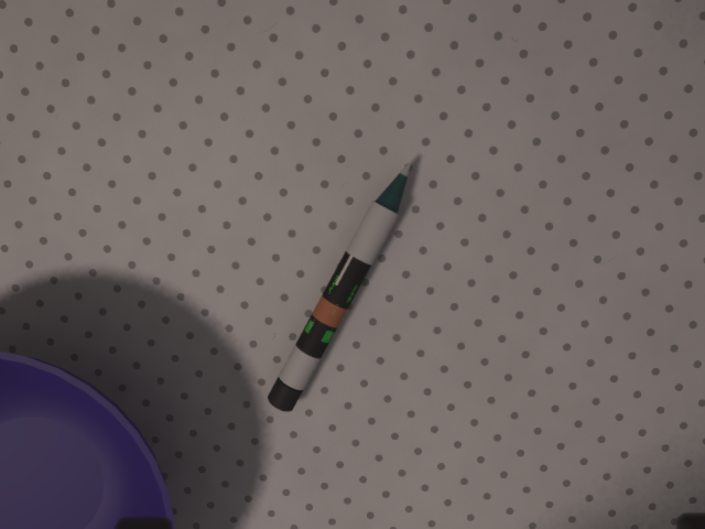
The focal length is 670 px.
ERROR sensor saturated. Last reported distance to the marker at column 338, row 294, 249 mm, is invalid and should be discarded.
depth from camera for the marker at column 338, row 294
roughly 297 mm

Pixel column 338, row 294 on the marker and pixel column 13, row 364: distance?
roughly 146 mm

